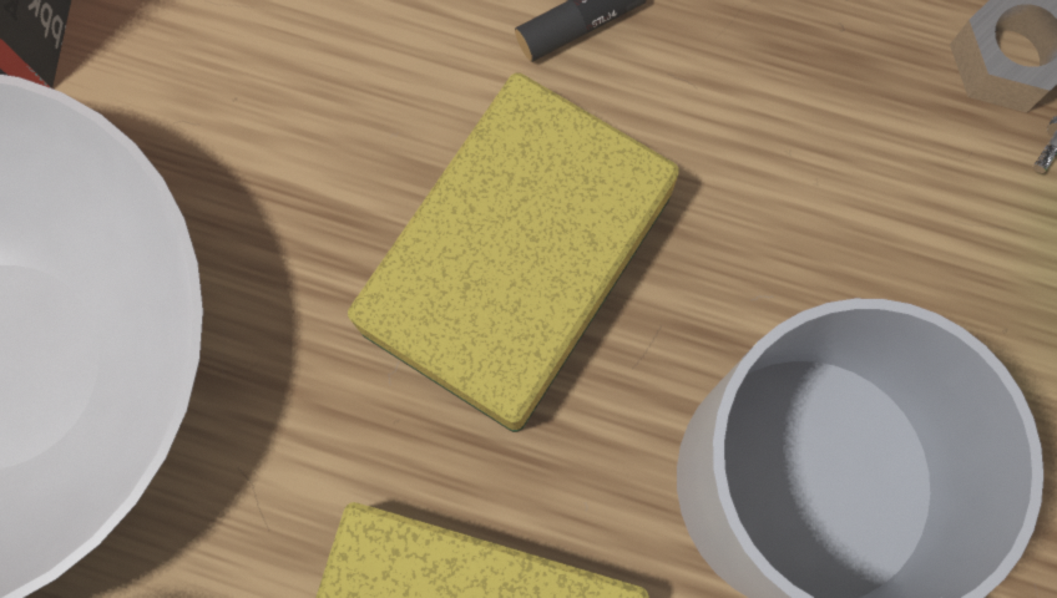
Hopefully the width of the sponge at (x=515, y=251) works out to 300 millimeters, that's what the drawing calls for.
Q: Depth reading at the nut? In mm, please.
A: ~401 millimeters.
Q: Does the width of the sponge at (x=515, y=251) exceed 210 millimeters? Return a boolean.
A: False
